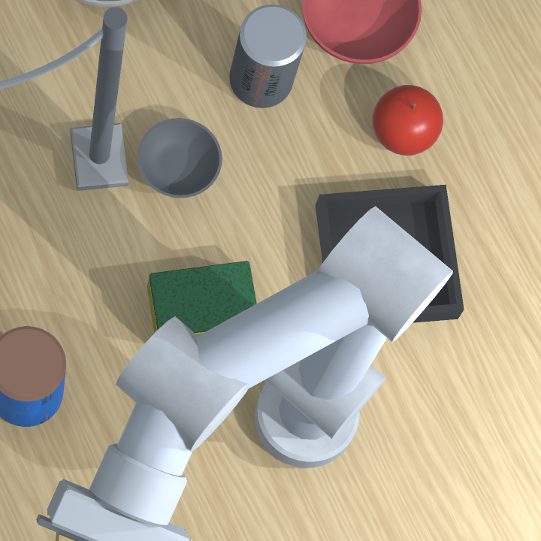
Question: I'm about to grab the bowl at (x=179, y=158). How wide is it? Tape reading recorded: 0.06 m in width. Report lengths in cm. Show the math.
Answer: True size ≈ 6.0 cm (given)
So the width is 6.0 cm.
